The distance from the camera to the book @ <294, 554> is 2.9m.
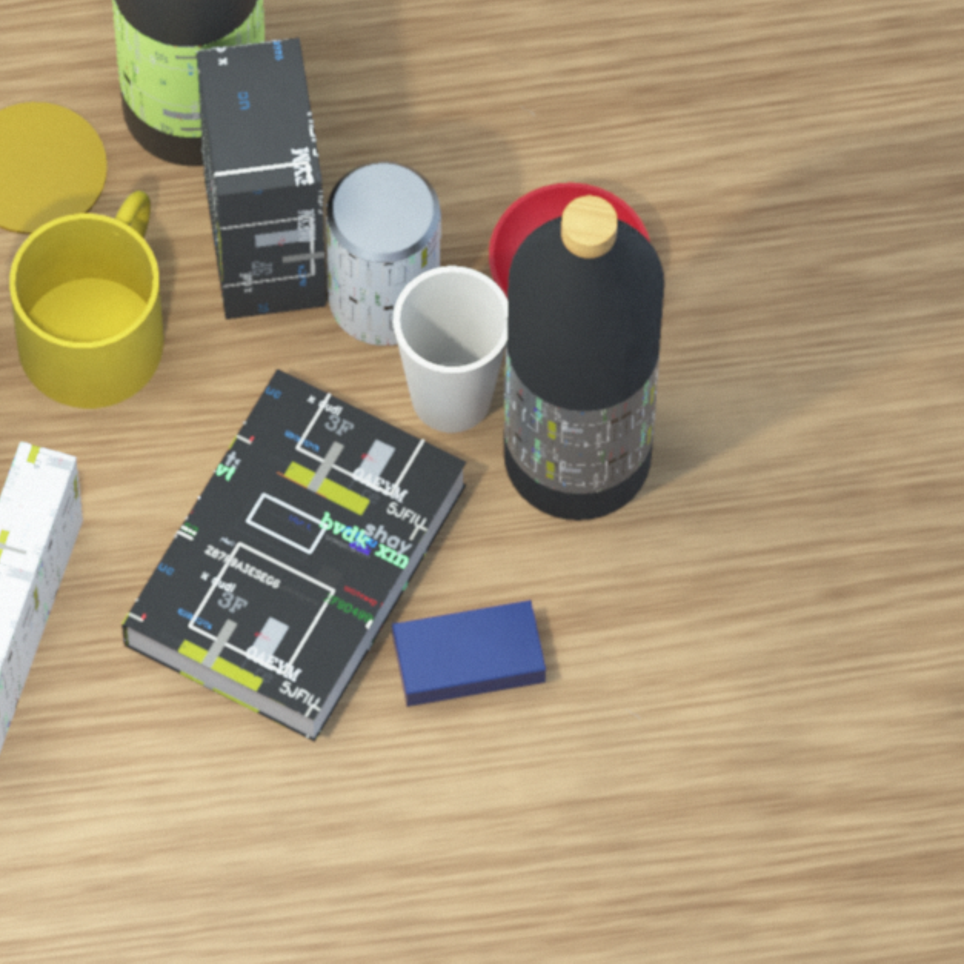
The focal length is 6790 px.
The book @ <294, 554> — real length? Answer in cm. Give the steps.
Distance from the camera: about 290.0 cm (your figure)
Edge pixels: (214, 690), (375, 417)
Size in the image = sqrt((375 - 214)^2 + (690 - 417)^2) = 317 px
Physical size = distance from the camera * size in the image / focal length = 290.0 * 317 / 6790 = 13.5 cm
